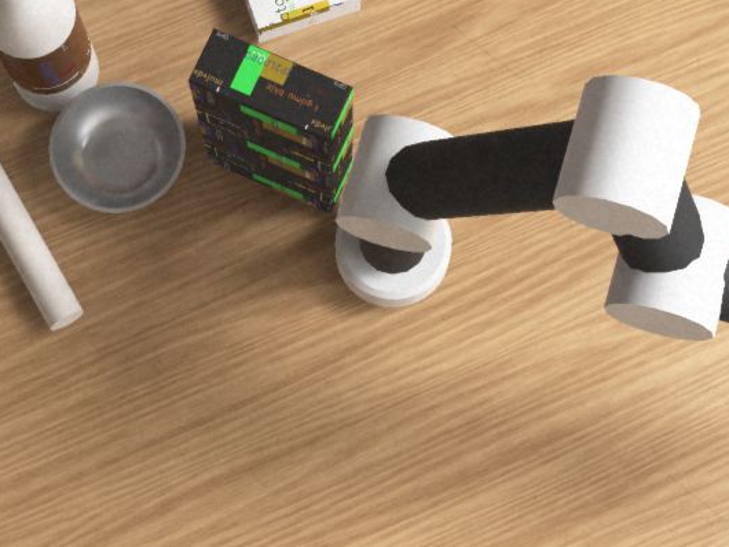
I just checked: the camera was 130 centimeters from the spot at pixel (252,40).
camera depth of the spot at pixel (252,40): 130 centimeters
